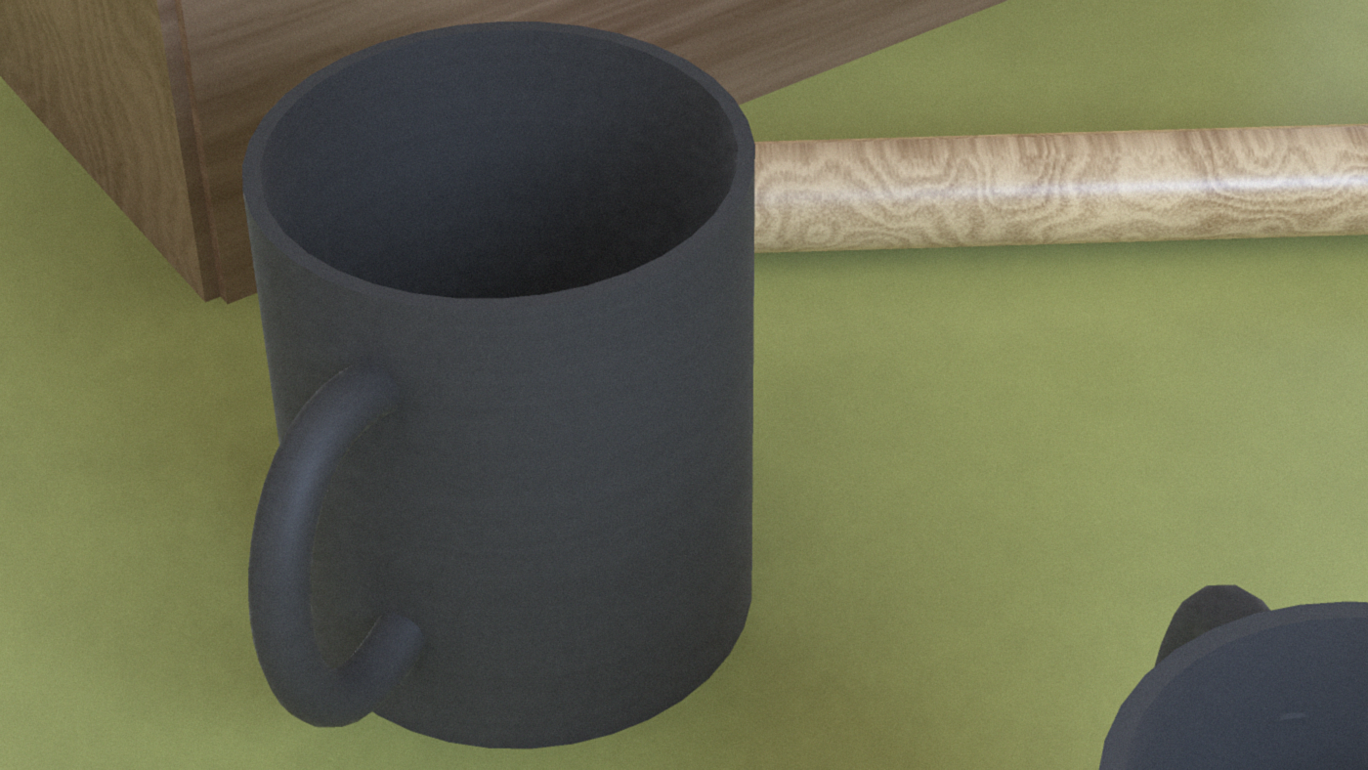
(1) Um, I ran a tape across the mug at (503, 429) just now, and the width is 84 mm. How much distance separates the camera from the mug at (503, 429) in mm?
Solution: 425 mm
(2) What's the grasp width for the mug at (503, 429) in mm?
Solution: 84 mm
